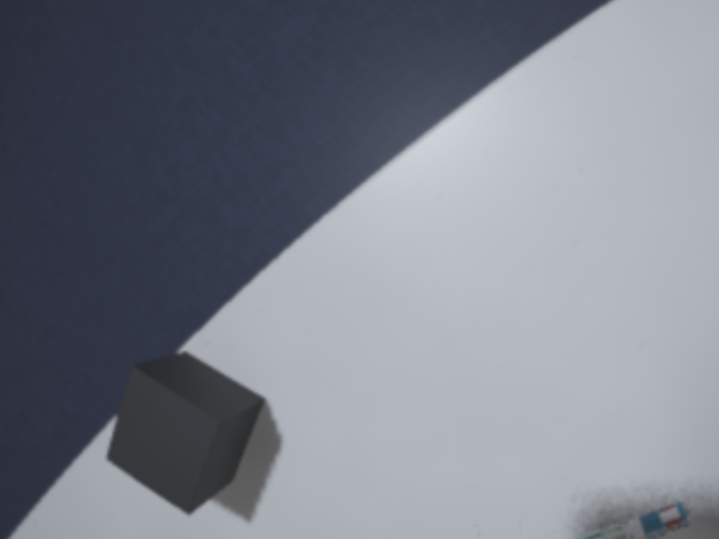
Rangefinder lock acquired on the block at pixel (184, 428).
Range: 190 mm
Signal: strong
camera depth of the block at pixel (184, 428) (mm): 190
